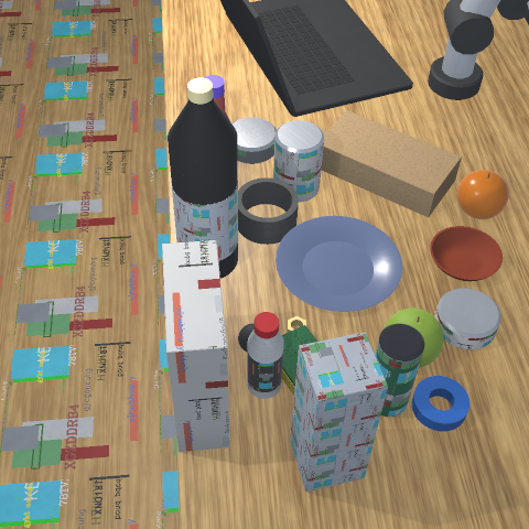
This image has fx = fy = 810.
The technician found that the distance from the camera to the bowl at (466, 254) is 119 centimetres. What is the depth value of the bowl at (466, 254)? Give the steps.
Distance = 119.0 cm (from the question)
There's nothing to calculate: the depth is 119.0 cm.
